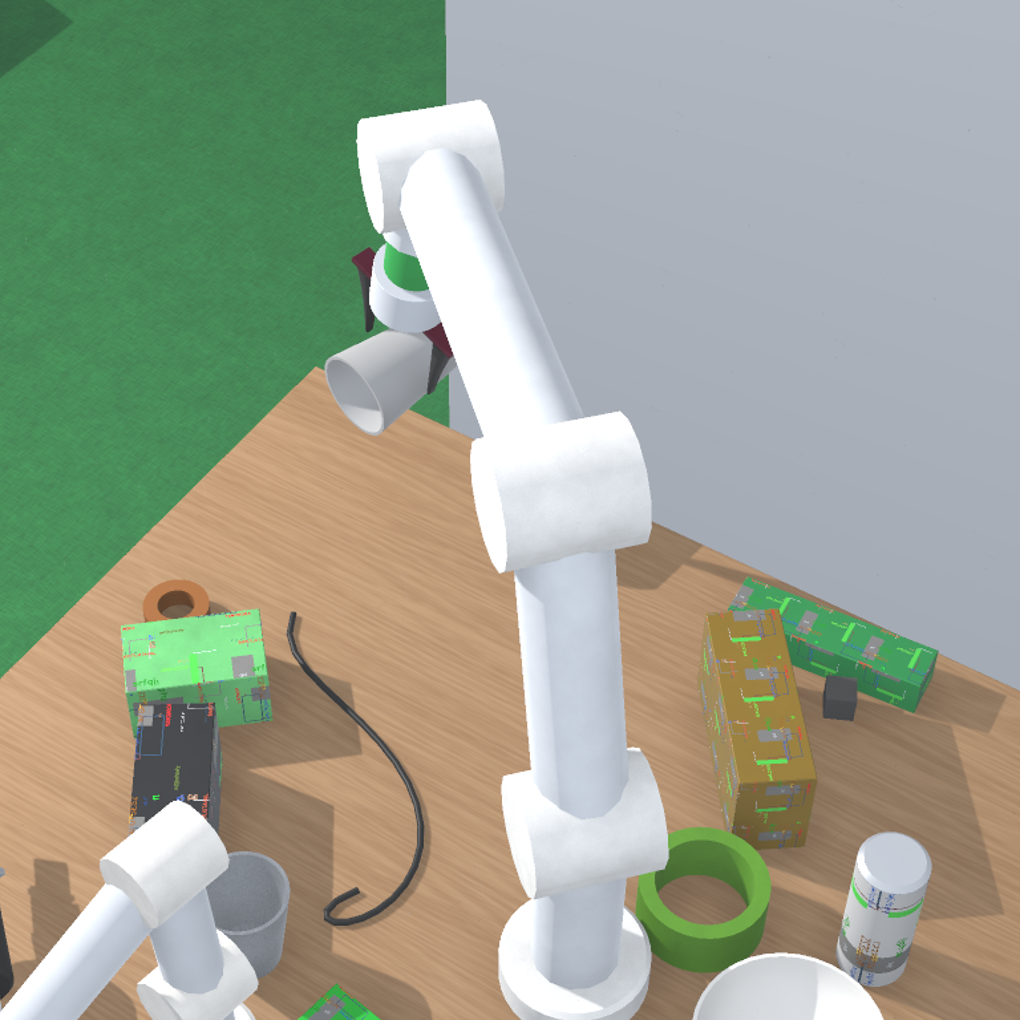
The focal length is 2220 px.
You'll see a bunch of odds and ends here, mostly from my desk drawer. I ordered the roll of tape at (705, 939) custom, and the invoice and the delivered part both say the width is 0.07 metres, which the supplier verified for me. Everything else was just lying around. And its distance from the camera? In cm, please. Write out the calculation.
Real span: about 7.0 cm (given)
Edges: (638, 888), (766, 911)
Span in pixels = sqrt((766 - 638)^2 + (911 - 888)^2) = 130 px
Depth = focal length * real span / span in pixels = 2220 * 7.0 / 130 = 119.5 cm
